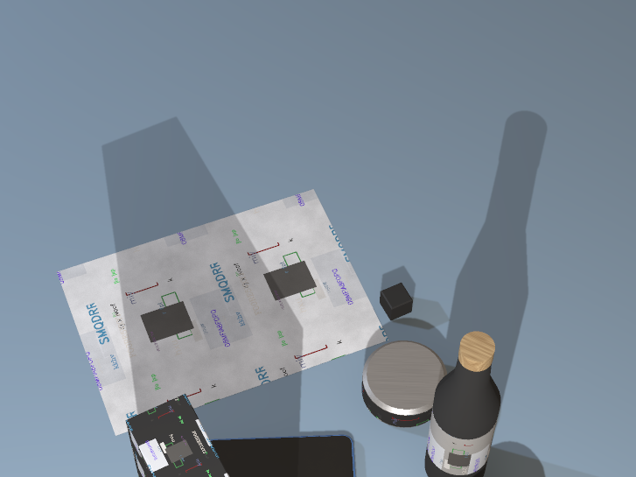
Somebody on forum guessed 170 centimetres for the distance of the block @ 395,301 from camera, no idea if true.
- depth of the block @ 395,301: 148 centimetres
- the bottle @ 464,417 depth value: 127 centimetres
